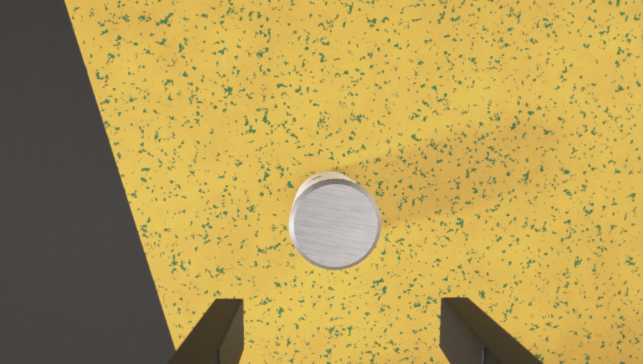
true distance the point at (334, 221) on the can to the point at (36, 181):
125 cm.
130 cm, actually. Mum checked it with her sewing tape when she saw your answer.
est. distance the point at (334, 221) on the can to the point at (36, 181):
130 cm.
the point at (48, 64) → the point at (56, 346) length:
94 cm.
